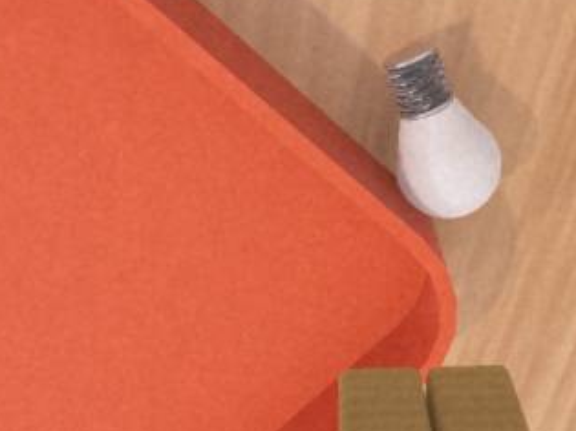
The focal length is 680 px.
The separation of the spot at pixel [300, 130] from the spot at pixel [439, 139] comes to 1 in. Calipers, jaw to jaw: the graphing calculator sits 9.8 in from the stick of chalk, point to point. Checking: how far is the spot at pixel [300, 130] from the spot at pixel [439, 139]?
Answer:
1 in
